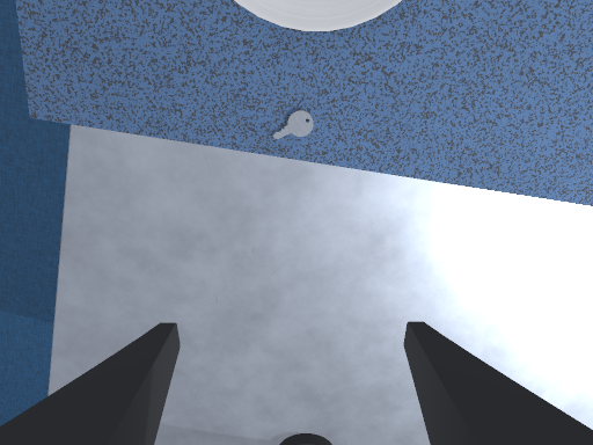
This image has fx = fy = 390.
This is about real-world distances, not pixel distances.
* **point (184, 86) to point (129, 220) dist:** 0.165 metres
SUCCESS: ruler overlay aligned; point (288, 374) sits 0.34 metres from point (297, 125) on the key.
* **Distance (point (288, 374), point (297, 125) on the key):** 0.34 metres
